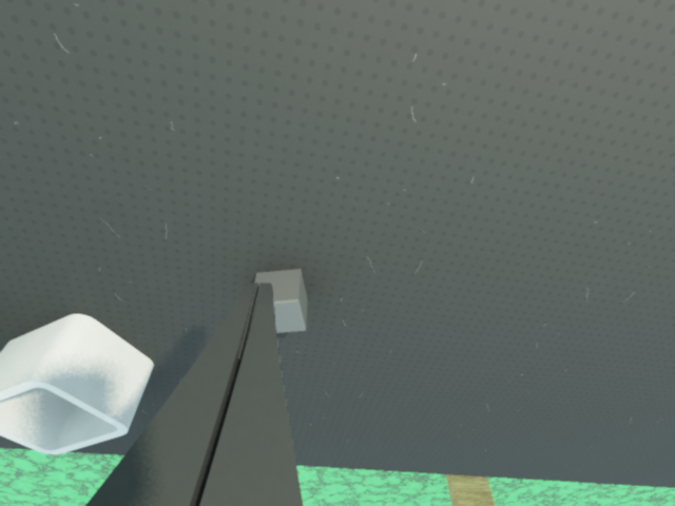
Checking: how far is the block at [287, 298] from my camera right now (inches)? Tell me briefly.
About 10.4 in.
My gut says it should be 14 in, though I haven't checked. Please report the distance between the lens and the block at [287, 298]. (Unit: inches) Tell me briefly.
10.4 in or so.
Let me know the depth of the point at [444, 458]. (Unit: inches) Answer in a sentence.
It's 20.1 in away.
